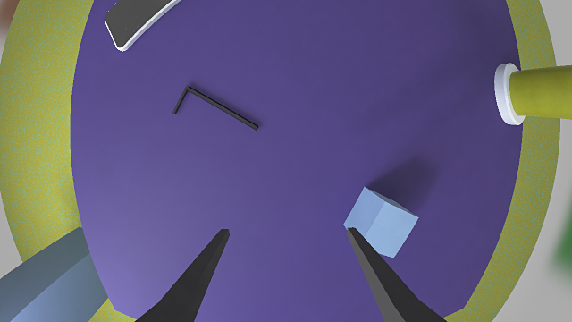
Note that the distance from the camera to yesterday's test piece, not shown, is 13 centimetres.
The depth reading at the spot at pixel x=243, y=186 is 17 centimetres.
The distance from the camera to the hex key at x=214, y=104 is 16 centimetres.
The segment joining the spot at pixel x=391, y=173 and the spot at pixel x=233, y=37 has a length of 19 centimetres.
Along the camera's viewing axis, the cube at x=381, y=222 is 14 centimetres out.
